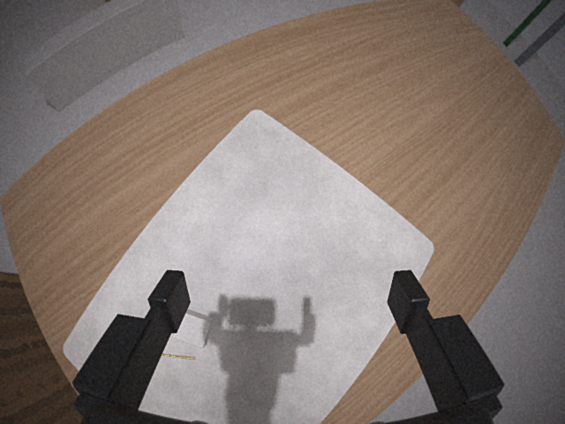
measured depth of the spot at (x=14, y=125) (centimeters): 108.6
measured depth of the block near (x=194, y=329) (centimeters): 28.7
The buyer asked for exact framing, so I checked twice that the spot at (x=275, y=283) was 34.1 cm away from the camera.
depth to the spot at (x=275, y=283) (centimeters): 34.1
